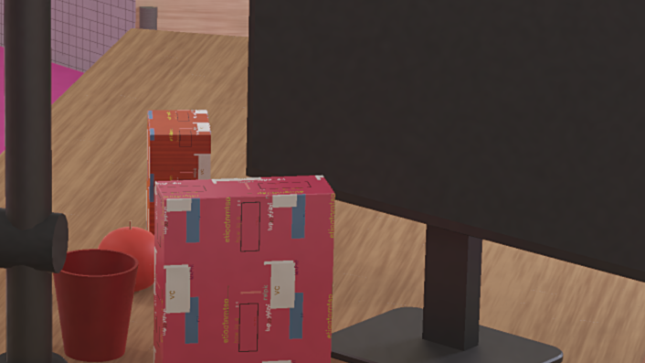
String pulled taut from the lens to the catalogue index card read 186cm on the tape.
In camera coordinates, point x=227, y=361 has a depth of 342cm.
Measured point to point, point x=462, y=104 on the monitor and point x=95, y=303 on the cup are 43cm apart.
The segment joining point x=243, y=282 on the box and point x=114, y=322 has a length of 17cm.
